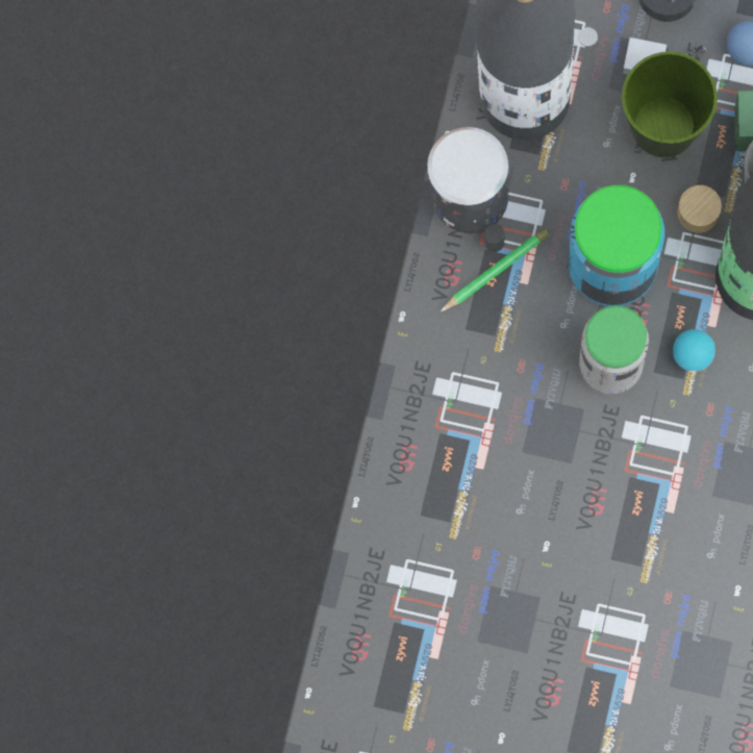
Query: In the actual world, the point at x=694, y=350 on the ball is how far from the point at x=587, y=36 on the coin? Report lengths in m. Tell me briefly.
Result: Just about 0.34m.
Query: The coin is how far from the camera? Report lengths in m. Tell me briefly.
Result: 2.31m.
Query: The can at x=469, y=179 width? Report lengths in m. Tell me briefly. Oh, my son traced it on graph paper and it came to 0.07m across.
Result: 0.07m wide.
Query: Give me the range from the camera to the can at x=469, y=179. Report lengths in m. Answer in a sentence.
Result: The camera is 2.12m from the can at x=469, y=179.
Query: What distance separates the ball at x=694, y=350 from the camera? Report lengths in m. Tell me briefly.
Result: 2.16m.
